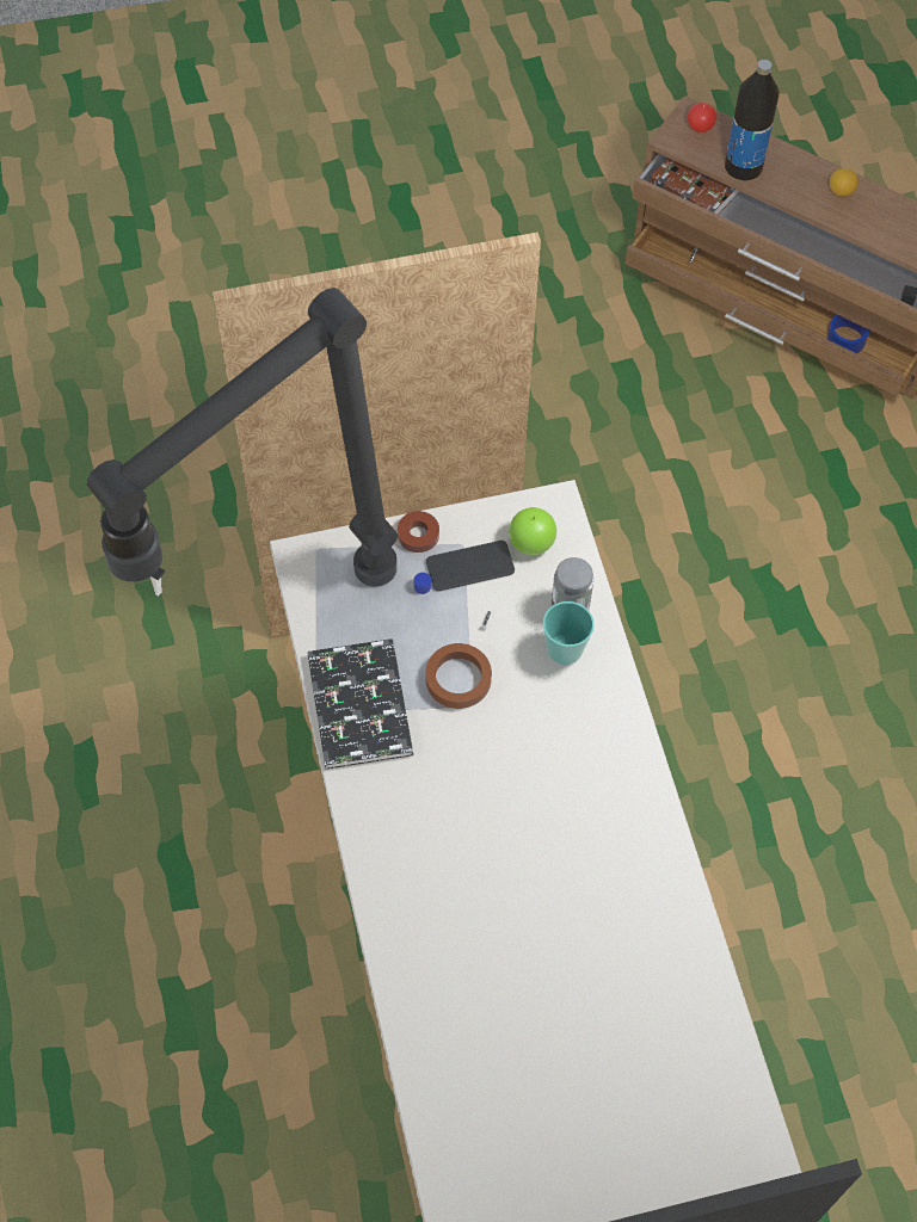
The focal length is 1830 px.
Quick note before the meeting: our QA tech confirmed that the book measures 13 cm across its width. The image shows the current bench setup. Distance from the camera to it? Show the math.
Physical span ≈ 13.0 cm, as given
Endpoints: (317, 710), (403, 696)
Span in pixels = sqrt((403 - 317)^2 + (710 - 696)^2) = 87 px
Distance = focal length * physical span / span in pixels = 1830 * 13.0 / 87 = 273.4 cm
